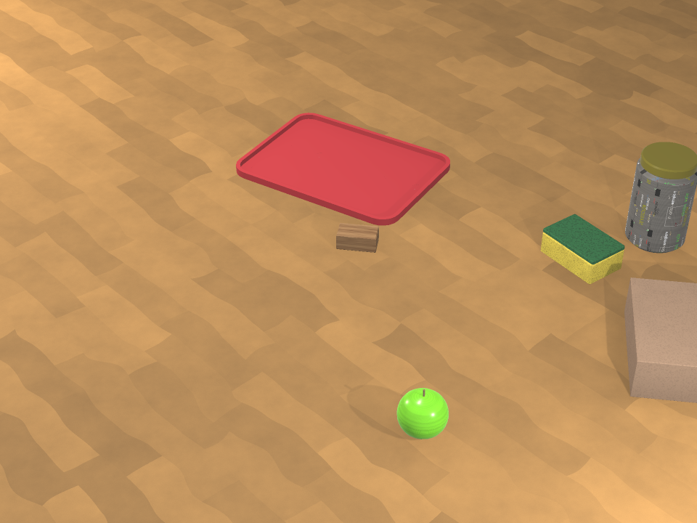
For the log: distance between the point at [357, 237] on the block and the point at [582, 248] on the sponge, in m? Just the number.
0.32
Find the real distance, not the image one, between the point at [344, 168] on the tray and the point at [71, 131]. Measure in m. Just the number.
0.47
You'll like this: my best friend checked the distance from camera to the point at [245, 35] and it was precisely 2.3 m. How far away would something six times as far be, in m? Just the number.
13.8
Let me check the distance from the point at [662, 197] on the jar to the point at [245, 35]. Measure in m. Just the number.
0.94
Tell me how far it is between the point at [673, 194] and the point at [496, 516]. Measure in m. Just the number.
0.58
